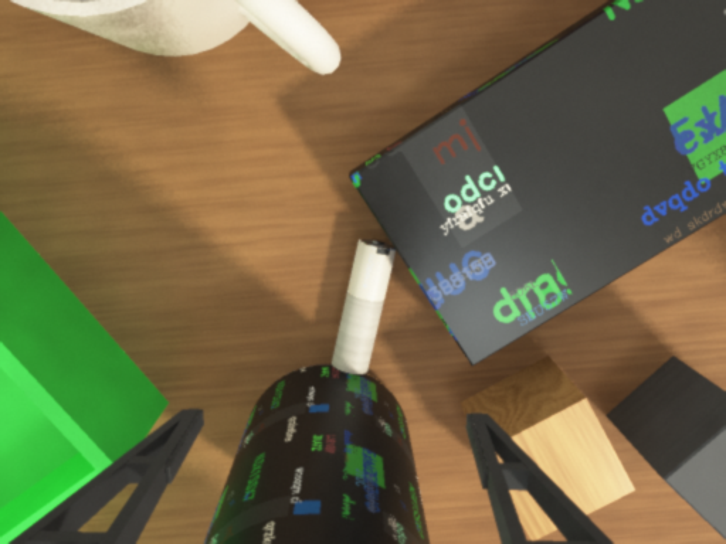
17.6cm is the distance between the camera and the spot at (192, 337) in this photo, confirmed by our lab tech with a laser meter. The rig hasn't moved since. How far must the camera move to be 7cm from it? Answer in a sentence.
That comes to 10.6cm.
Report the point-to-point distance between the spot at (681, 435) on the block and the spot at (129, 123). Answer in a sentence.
As the crow flies, the spot at (681, 435) on the block to the spot at (129, 123) is 16.6cm.
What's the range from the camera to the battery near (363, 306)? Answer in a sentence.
Relative to the camera, the battery near (363, 306) sits at a depth of 16.4cm.
